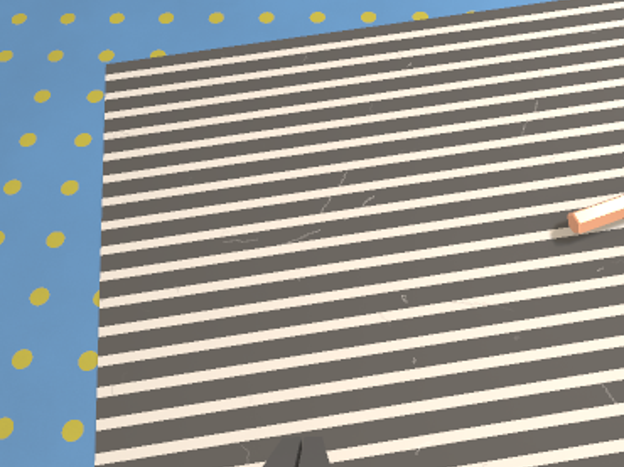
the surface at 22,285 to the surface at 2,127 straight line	87 millimeters
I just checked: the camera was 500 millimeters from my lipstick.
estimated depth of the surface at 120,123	317 millimeters
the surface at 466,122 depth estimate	303 millimeters
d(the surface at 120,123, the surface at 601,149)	217 millimeters
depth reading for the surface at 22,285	279 millimeters
